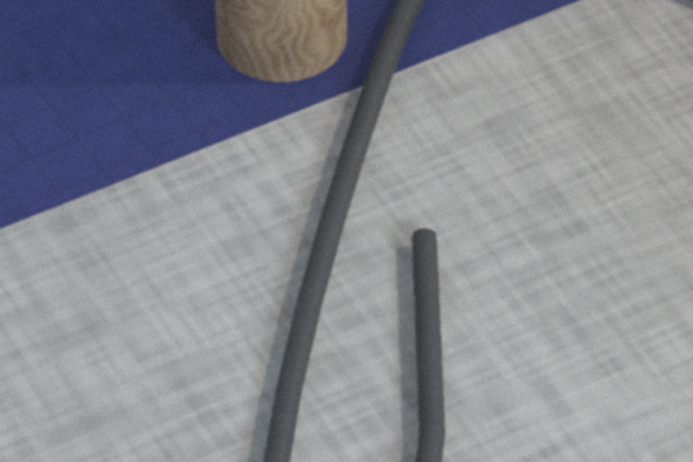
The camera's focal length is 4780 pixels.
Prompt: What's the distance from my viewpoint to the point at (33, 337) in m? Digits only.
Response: 1.111

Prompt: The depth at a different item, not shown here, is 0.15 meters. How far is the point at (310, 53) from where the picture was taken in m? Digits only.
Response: 1.162

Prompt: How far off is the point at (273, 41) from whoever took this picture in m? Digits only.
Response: 1.157

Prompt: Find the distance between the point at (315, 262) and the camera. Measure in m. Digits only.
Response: 1.118

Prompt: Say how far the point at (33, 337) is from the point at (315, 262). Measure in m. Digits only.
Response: 0.068

